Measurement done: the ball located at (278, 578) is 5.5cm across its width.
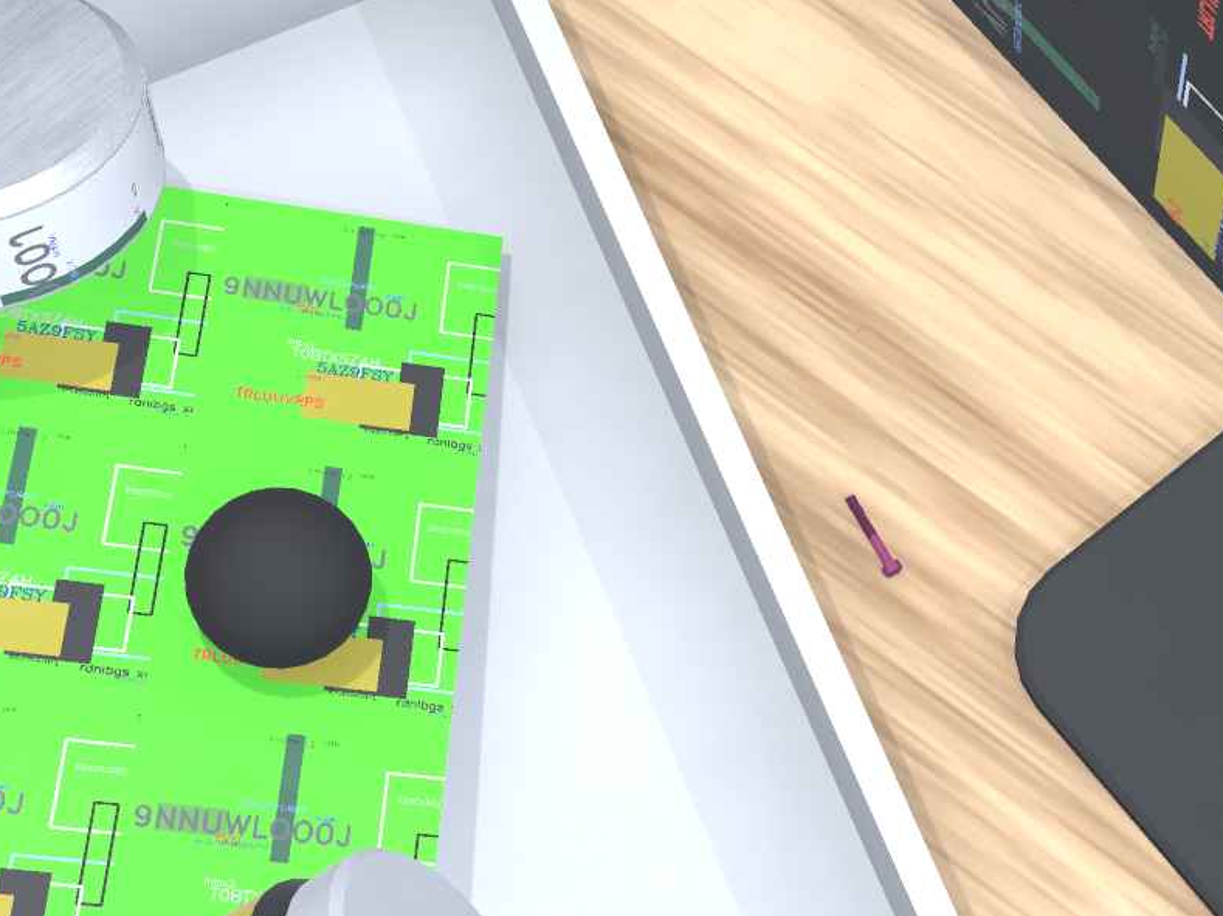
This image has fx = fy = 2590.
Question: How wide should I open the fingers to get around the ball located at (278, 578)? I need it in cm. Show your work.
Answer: Real size ≈ 5.5 cm, as given
No estimate is needed, so the answer is 5.5 cm.
